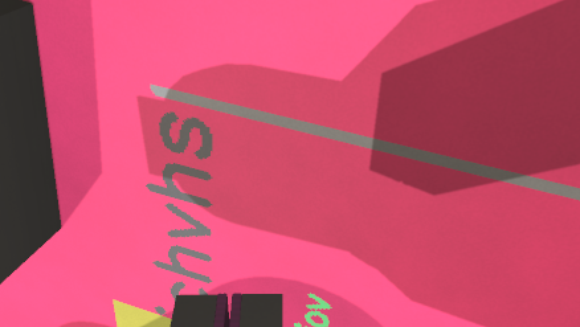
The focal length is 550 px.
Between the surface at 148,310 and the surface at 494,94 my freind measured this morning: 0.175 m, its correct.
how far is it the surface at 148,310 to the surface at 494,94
That's given as 0.175 m.
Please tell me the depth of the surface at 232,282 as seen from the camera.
It's 0.216 m away.
